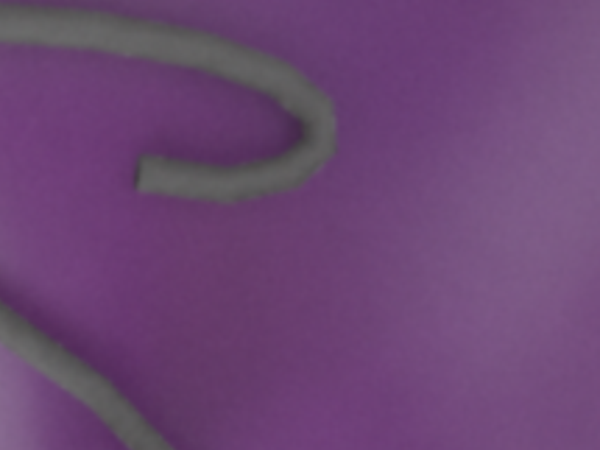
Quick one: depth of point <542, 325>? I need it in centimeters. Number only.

10.6

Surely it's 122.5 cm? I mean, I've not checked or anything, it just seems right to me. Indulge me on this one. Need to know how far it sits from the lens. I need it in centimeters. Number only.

10.6

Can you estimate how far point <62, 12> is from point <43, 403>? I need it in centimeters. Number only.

4.5

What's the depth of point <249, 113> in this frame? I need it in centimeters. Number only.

8.5

